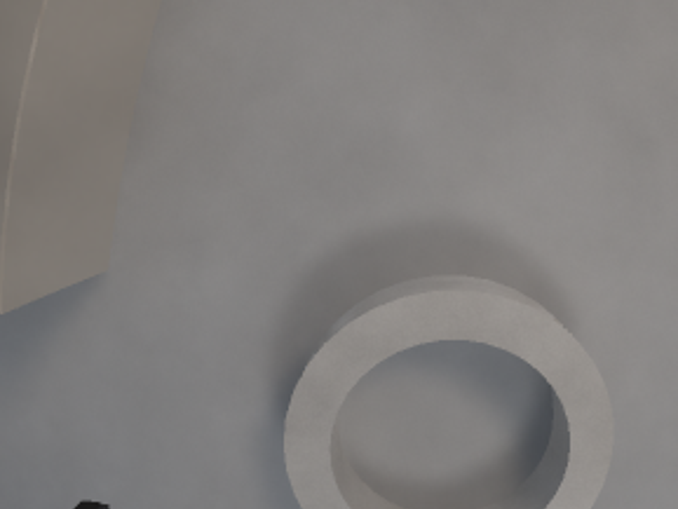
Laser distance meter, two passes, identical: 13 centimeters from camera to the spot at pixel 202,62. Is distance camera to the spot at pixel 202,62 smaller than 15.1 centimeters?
Yes.
